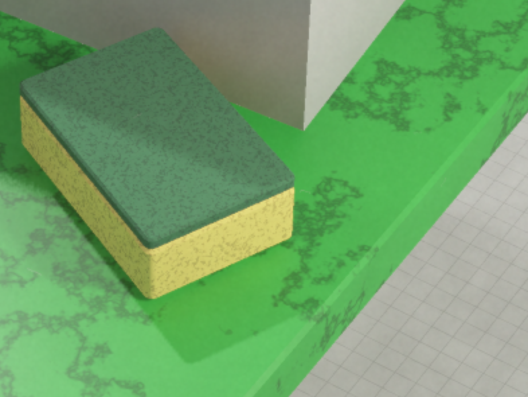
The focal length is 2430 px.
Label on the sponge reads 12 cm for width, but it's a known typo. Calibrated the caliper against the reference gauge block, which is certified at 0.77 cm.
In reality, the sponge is 7.2 cm wide.
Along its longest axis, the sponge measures 10.6 cm.
